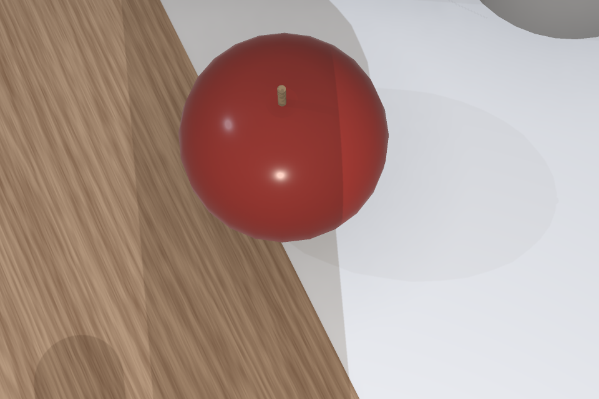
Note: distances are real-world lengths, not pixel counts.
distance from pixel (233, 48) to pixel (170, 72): 2 inches.
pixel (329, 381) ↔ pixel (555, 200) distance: 4 inches.
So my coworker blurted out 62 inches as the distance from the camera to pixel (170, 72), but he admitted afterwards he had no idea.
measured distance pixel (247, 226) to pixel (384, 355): 3 inches.
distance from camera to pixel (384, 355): 13 inches.
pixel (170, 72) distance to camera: 14 inches.
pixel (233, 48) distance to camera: 12 inches.
